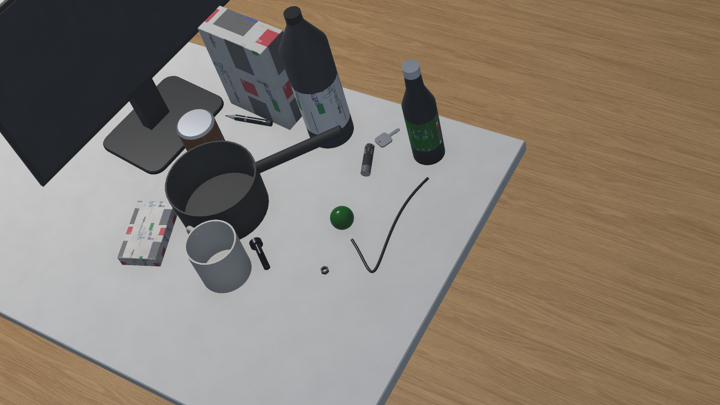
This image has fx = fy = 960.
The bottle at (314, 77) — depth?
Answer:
1.68 m
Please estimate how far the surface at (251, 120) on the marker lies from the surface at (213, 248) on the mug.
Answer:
0.31 m
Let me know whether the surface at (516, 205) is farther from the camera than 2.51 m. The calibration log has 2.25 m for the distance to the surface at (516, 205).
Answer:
nope
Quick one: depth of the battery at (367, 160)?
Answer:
1.64 m
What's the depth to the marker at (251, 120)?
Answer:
1.75 m
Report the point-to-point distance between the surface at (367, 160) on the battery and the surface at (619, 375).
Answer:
0.74 m
